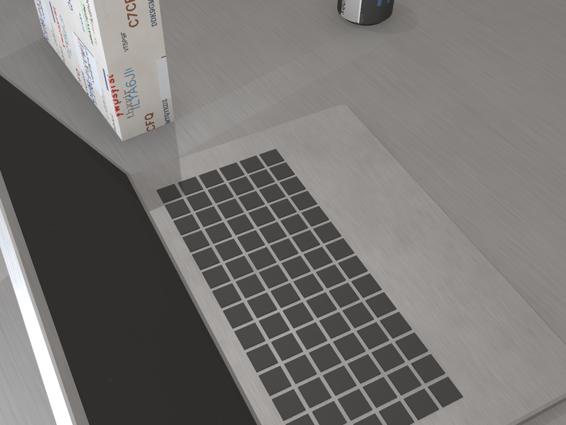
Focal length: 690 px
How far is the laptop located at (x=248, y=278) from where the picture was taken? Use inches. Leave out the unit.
19.9

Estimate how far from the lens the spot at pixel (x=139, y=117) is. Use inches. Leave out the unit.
24.2

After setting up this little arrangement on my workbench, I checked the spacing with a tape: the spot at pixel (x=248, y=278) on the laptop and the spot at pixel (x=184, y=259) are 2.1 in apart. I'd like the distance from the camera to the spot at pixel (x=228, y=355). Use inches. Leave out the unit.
18.6

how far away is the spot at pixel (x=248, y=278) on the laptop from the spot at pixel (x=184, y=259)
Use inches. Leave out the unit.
2.1

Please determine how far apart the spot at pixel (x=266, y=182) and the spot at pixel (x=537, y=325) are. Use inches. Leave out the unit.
9.5

